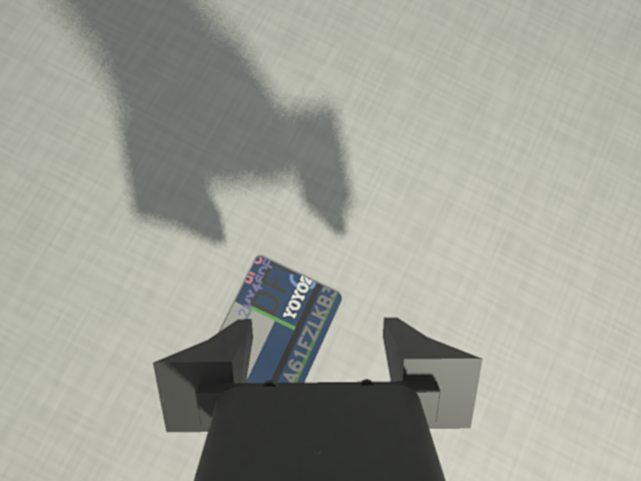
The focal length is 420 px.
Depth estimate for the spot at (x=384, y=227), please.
24.6 cm
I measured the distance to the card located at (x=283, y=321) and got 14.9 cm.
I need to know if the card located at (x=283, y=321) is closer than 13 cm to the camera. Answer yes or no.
no
